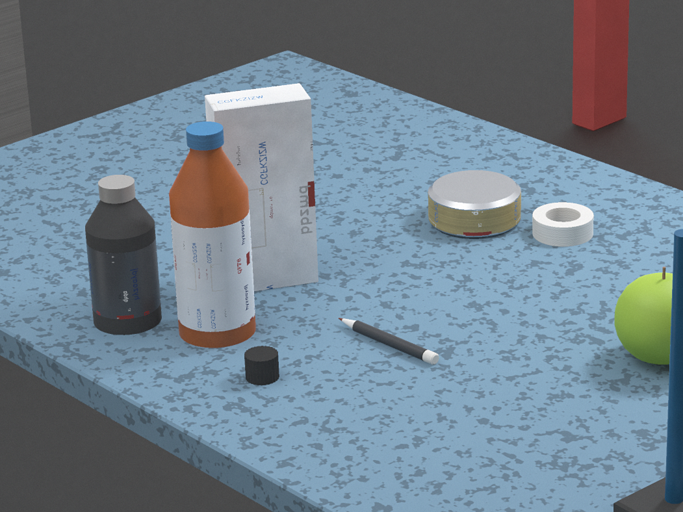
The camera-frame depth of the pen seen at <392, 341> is 1.81 metres.
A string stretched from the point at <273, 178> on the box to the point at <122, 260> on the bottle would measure 0.15 metres.
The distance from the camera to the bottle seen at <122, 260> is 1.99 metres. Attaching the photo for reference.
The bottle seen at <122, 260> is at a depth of 1.99 metres.
